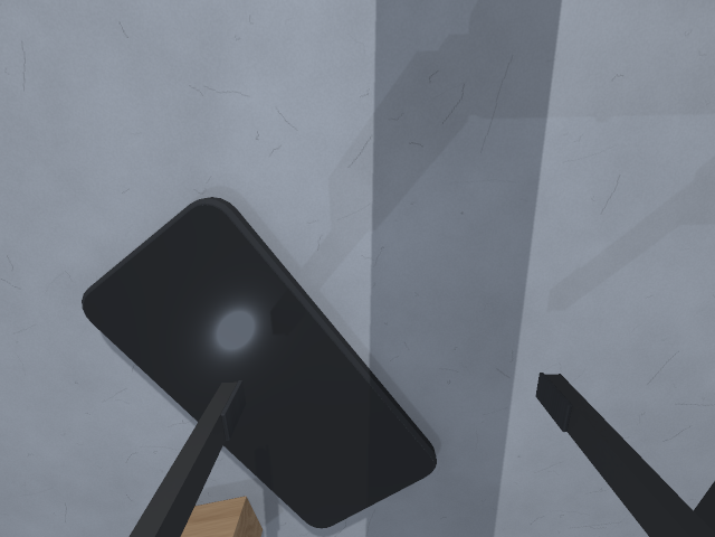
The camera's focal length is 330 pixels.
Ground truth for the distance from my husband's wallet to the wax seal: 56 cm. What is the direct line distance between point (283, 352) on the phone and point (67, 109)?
11.6 cm
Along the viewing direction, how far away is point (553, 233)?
12.9 cm
